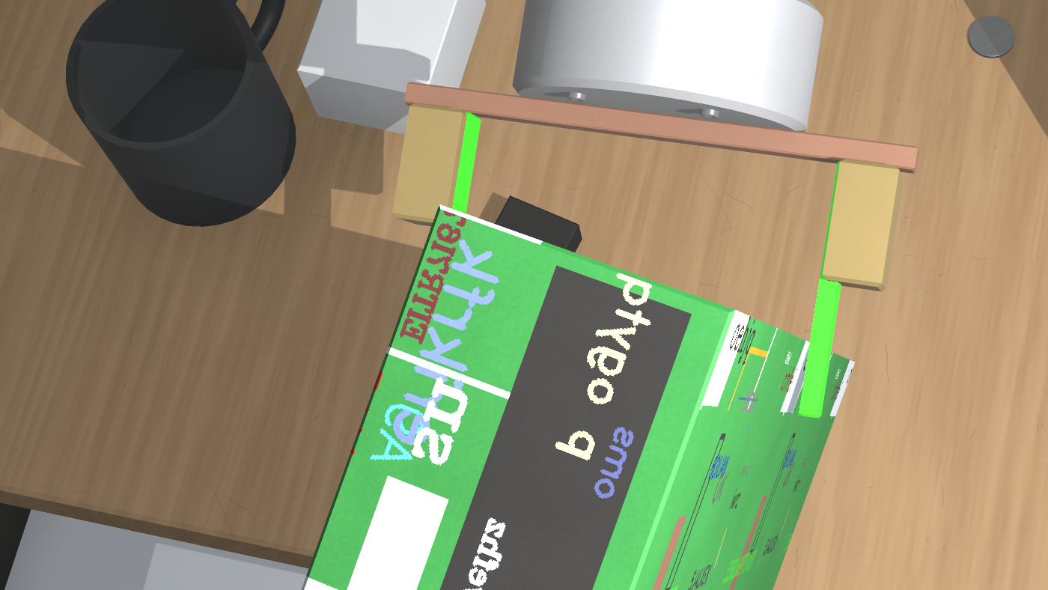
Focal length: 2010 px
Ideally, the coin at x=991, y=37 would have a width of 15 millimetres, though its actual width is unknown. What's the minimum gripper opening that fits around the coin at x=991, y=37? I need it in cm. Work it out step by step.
Depth ≈ 85.8 cm
Endpoints: (968, 37), (1014, 37)
Apparent span = 1014 − 968 = 46 px
Actual span = depth × apparent span ÷ focal length = 85.8 × 46 ÷ 2010 = 2.0 cm
